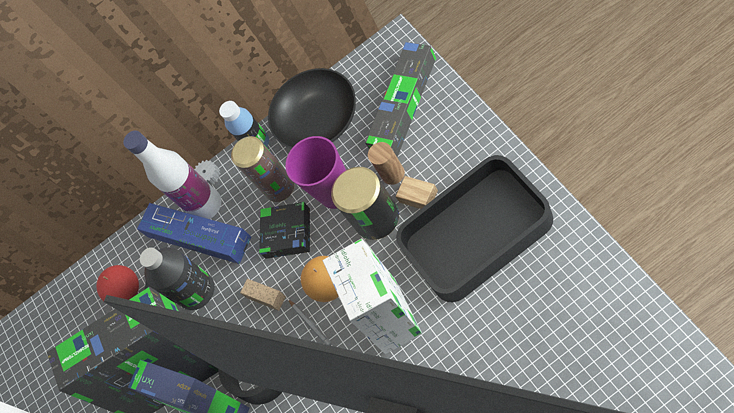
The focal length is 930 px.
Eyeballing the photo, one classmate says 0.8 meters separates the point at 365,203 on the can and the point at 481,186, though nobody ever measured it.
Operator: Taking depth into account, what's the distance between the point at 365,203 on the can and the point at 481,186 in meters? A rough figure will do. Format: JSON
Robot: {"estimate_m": 0.2}
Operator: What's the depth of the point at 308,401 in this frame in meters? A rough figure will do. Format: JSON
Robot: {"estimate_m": 1.3}
